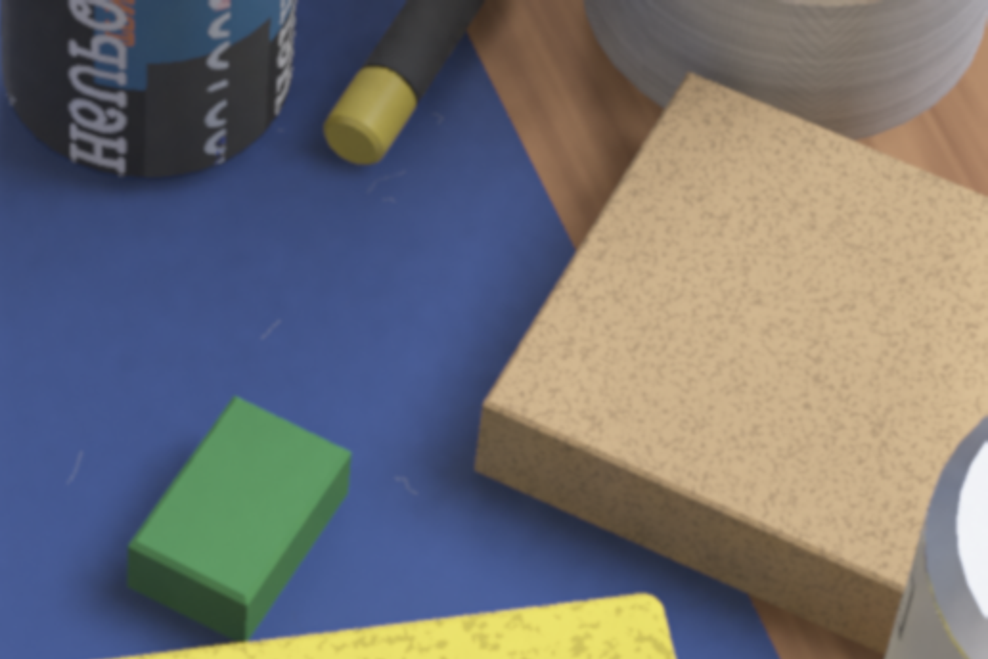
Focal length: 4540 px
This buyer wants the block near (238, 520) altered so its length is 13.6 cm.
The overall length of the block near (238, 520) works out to 3.8 cm.
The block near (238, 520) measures 2.6 cm across.
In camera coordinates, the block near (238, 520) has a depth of 76.2 cm.
